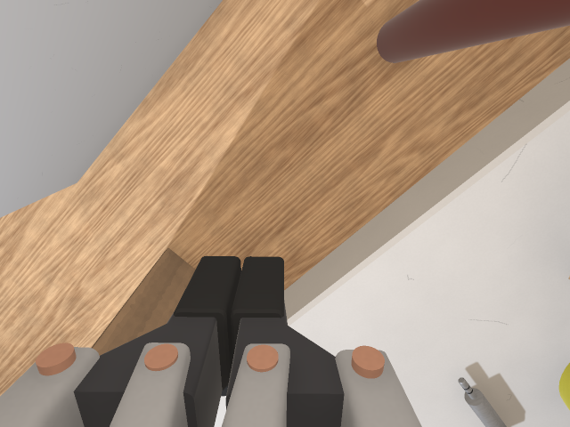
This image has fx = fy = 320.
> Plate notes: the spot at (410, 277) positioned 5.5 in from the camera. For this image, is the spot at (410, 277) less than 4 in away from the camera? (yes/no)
No.
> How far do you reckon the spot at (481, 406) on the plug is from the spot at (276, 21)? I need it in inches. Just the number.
29.5
